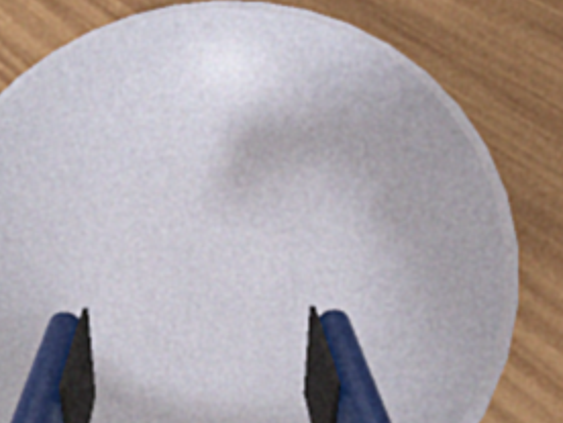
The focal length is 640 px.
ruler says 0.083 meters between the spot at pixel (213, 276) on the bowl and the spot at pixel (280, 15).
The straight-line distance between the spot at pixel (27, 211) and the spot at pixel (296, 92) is 0.094 meters.
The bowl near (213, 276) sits 0.196 meters from the camera.
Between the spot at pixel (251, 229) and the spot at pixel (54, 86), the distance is 0.078 meters.
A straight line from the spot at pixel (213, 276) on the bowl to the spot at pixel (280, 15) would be 0.083 meters long.
